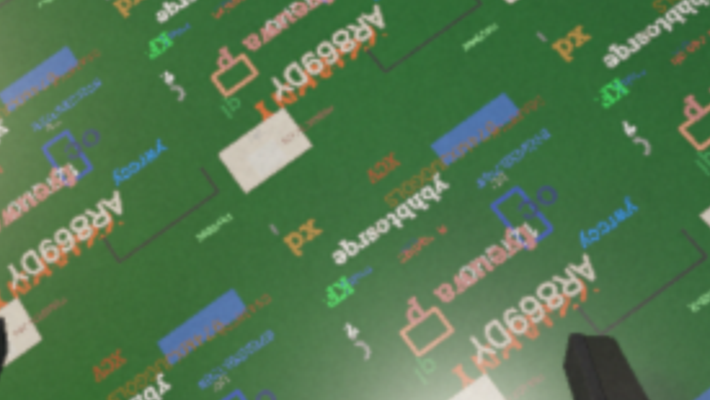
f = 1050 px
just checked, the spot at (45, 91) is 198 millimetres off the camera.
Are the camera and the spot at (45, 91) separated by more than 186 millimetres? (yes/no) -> Yes.
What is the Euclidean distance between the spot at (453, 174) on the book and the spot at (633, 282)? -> 35 millimetres.
